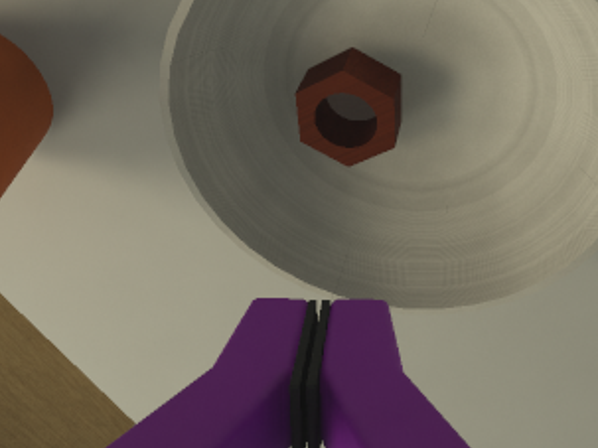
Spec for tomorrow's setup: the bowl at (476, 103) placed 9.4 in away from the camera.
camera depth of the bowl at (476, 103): 9.1 in
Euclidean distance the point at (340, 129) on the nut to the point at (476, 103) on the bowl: 1.9 in
